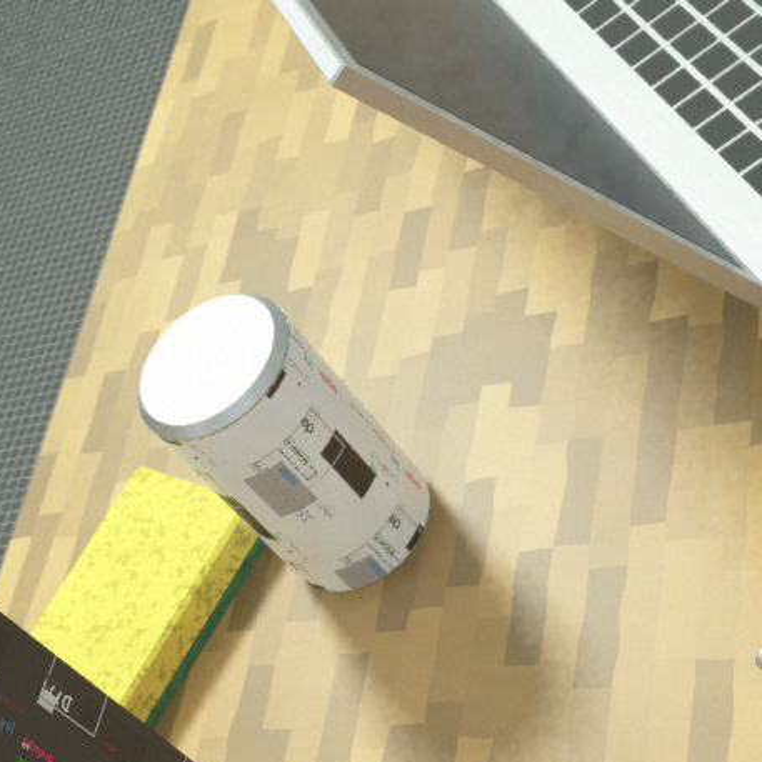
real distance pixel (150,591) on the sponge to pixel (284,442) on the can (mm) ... 128
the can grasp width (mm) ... 64
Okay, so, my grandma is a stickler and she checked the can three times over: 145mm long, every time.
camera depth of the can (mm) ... 673
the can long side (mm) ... 145
